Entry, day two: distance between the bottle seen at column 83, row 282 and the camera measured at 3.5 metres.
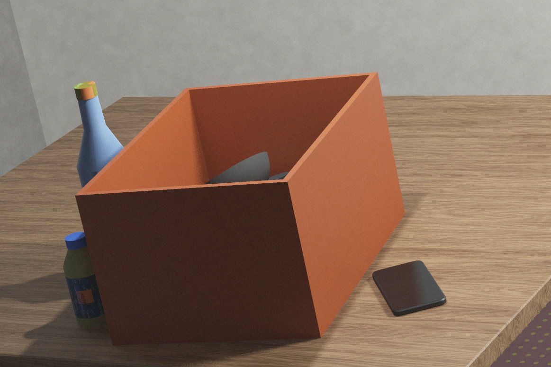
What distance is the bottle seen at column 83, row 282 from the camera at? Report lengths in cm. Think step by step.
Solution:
Depth ≈ 350.0 cm (from the question)
So the depth is 350.0 cm.
